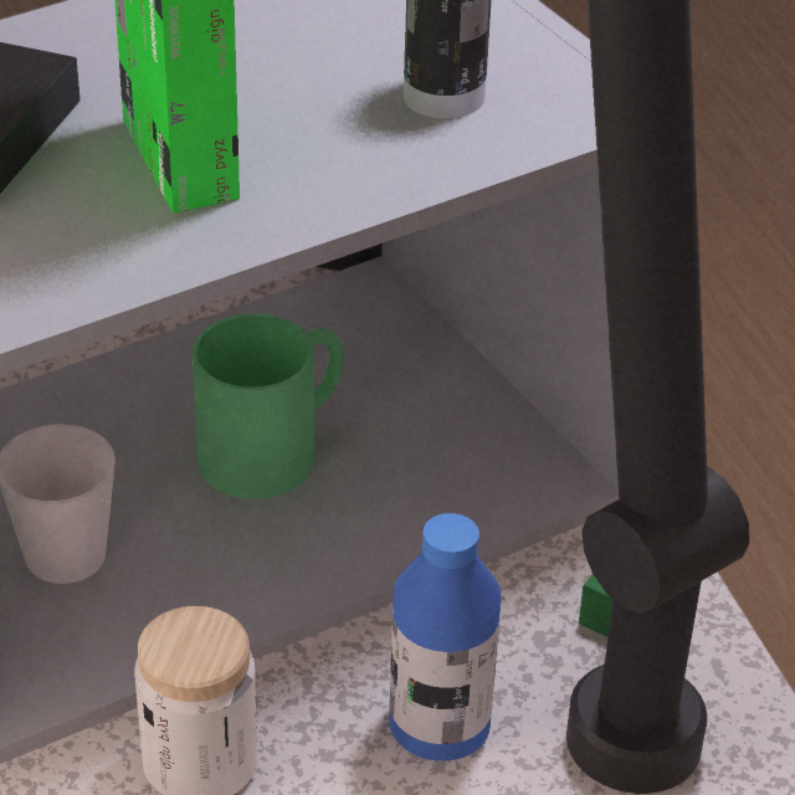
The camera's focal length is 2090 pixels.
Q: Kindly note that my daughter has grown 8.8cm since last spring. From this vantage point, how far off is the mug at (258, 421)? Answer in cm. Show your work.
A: Real size ≈ 8.0 cm
Endpoints: (194, 391), (314, 421)
Apparent size = √((314 - 194)² + (421 - 391)²) = 124 px
Distance from the camera = focal length × real size / apparent size = 2090 × 8.0 / 124 = 134.8 cm
